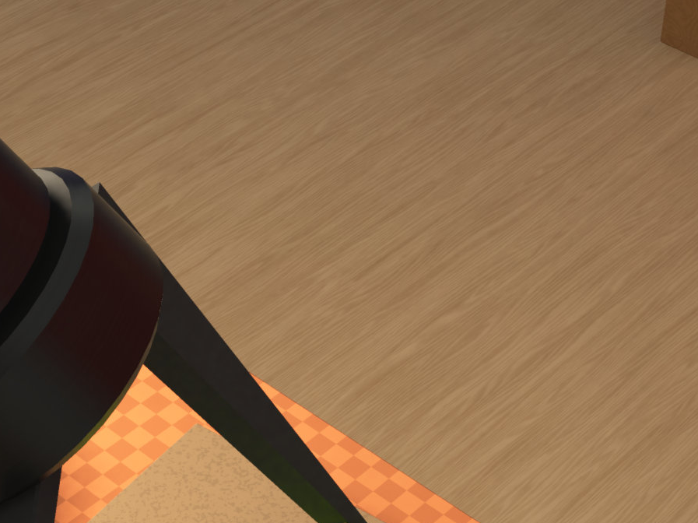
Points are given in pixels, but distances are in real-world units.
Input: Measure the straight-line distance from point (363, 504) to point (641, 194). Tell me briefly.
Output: Somewhere around 178.3cm.
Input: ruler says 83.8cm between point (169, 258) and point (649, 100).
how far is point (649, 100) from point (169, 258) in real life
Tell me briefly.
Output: Straight line: 83.8cm.
